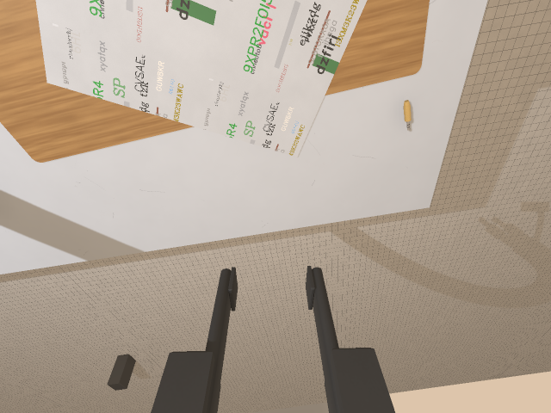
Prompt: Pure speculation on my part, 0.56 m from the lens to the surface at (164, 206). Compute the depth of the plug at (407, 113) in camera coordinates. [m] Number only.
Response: 0.333

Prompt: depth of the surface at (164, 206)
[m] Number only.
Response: 0.402

